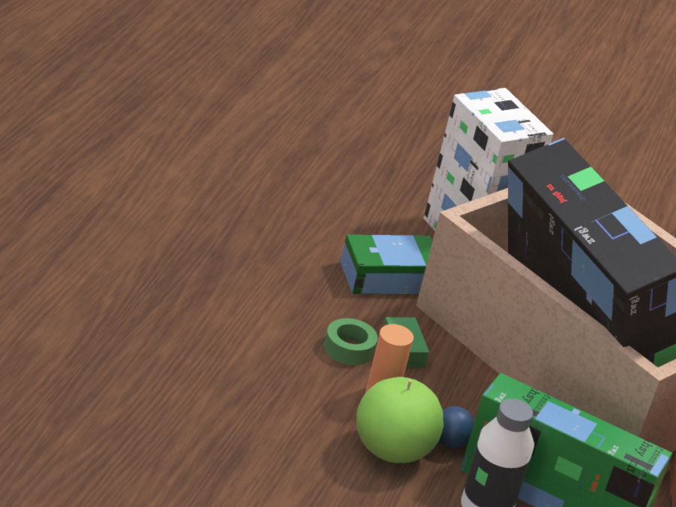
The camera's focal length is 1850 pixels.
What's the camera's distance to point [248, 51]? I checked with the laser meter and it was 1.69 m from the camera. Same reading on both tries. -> 1.69 m
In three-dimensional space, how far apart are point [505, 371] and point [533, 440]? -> 0.14 m
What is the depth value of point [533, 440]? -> 1.23 m
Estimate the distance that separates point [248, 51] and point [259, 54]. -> 0.01 m
